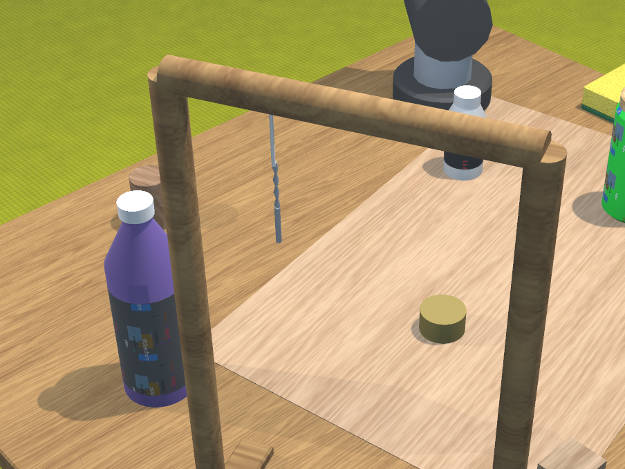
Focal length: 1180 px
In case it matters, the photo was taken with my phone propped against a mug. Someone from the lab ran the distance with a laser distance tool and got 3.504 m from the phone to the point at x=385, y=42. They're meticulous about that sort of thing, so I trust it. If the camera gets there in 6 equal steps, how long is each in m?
0.584

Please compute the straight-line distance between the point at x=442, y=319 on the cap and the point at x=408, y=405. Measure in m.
0.1

